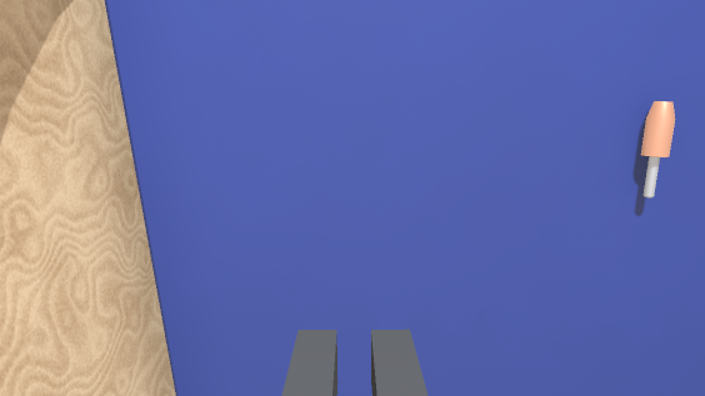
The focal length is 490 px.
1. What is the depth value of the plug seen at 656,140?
~205 millimetres.
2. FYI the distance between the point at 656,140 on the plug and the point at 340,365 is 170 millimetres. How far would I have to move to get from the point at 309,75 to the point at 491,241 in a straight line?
~109 millimetres.
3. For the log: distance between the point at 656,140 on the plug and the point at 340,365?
170 millimetres.
